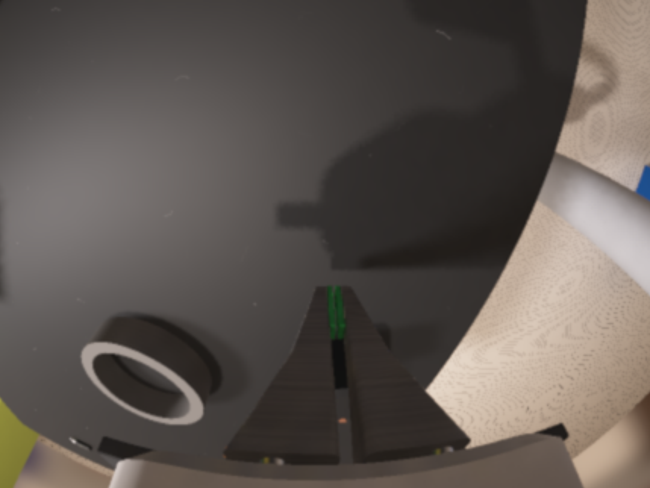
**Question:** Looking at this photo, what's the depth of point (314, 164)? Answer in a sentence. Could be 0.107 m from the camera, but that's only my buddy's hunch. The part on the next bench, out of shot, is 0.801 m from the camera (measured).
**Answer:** The scene depth at point (314, 164) is 0.122 m.

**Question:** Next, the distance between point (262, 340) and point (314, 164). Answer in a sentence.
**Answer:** The Euclidean distance from point (262, 340) to point (314, 164) measures 0.106 m.

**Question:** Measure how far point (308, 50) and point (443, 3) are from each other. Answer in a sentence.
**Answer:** Between point (308, 50) and point (443, 3), the distance is 0.058 m.

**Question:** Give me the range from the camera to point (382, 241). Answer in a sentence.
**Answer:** The camera sees point (382, 241) at a depth of 0.14 m.

